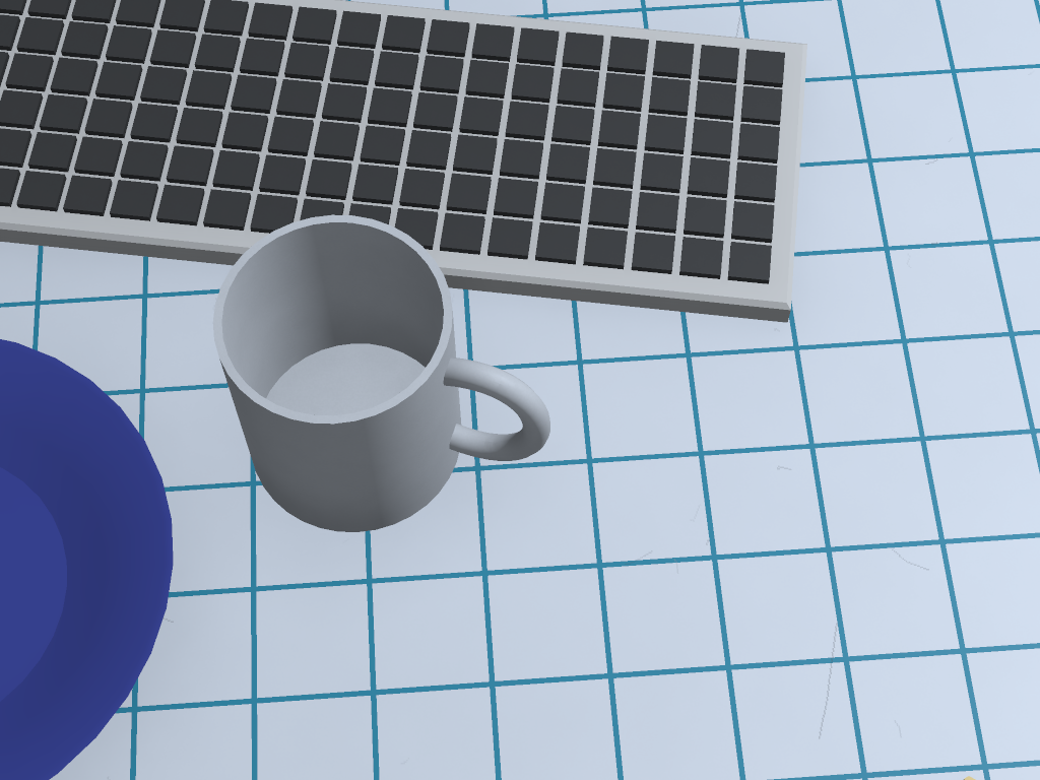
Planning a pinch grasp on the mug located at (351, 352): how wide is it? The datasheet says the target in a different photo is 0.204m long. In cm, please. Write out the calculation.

Depth ≈ 62.8 cm
Edge pixels: (241, 424), (452, 318)
Apparent span = √((452 - 241)² + (424 - 318)²) = 236 px
Focal length ≈ 1830 px
Real span = depth × apparent span / focal length = 62.8 × 236 / 1830 = 8.1 cm
